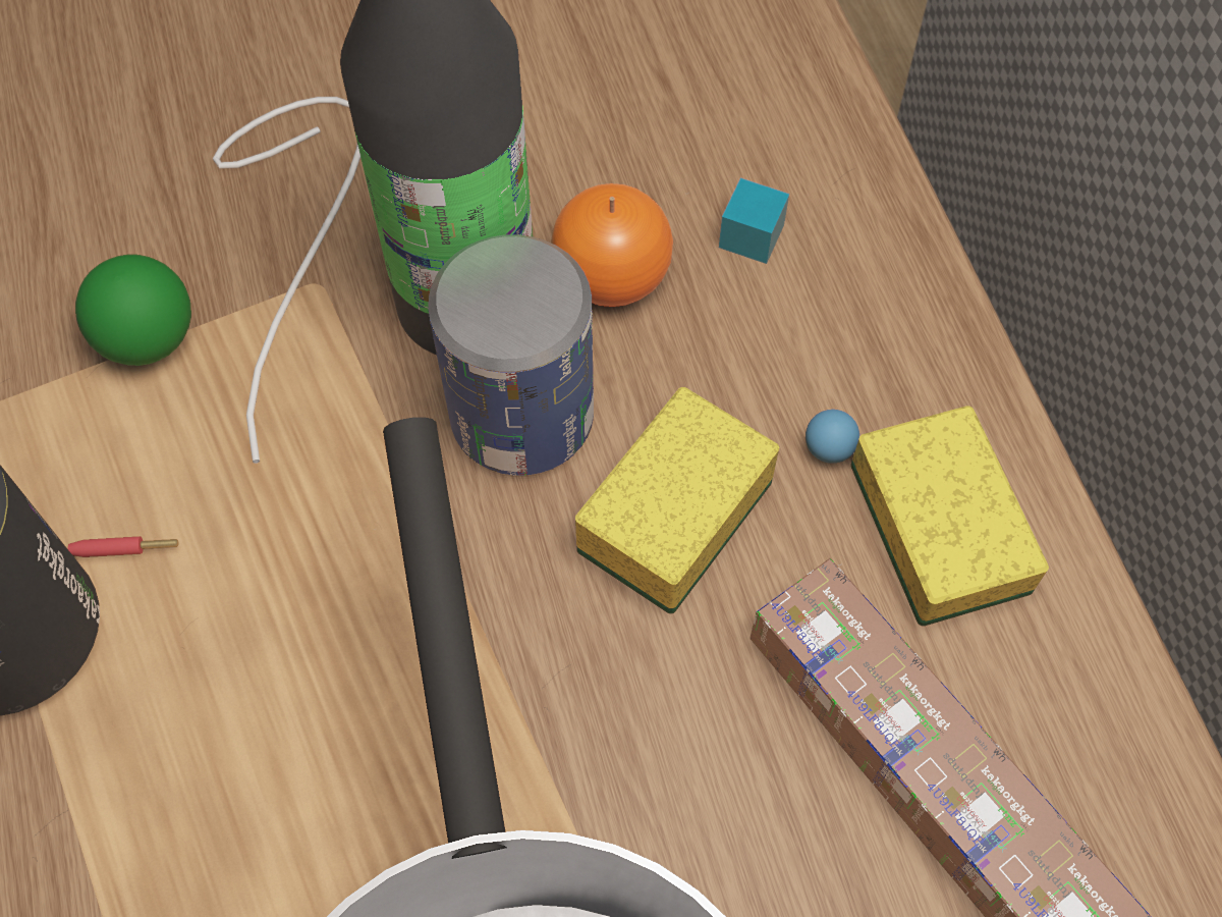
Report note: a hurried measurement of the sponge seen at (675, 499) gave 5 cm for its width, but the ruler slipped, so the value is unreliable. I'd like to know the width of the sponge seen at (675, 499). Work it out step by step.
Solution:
Depth ≈ 70.6 cm
Edges: (623, 457), (730, 538)
Size in pixels = √((730 − 623)² + (538 − 457)²) = 134 px
Focal length ≈ 1470 px
Physical size = depth × size in pixels / focal length = 70.6 × 134 / 1470 = 6.4 cm
